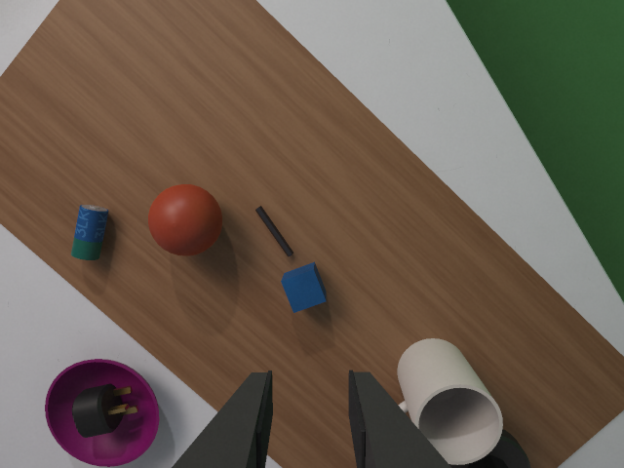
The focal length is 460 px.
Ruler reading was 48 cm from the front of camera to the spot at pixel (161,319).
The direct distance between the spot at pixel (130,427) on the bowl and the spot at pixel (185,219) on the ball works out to 25.7 cm.
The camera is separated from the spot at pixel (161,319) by 48 cm.
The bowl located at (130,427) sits 49.7 cm from the camera.
